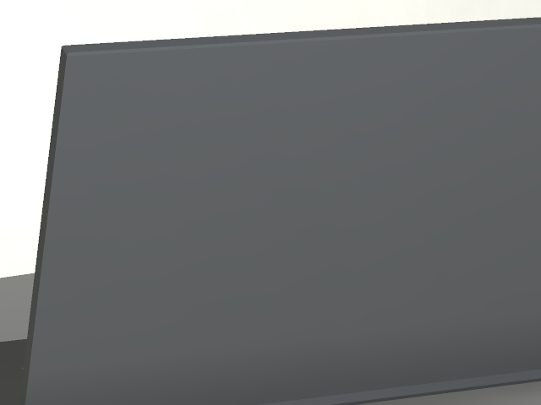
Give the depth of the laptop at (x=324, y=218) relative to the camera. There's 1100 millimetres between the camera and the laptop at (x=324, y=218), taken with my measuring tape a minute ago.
1100 millimetres

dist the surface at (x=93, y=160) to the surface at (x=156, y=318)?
106 millimetres

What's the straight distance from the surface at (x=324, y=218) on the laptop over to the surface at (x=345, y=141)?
45 millimetres

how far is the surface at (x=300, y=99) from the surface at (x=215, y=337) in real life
140 millimetres

